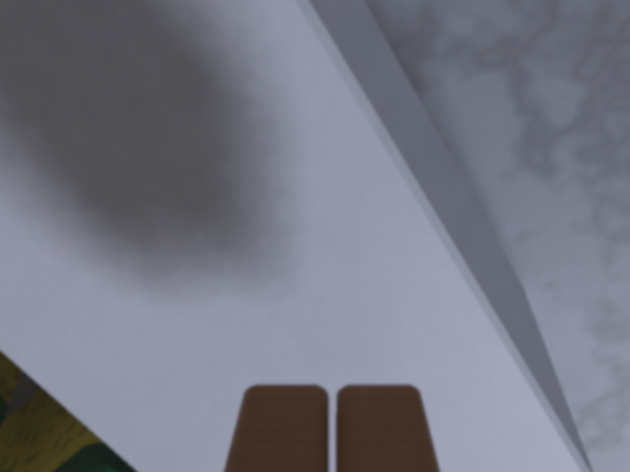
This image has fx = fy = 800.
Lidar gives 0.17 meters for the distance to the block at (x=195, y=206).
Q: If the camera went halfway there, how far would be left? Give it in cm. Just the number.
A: 8.5
